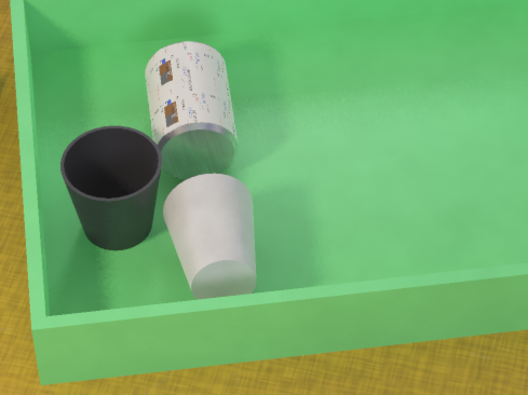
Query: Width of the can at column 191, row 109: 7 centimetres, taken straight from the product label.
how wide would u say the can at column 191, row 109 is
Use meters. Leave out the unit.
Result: 0.07
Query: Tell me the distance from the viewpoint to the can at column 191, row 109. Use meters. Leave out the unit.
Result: 1.89
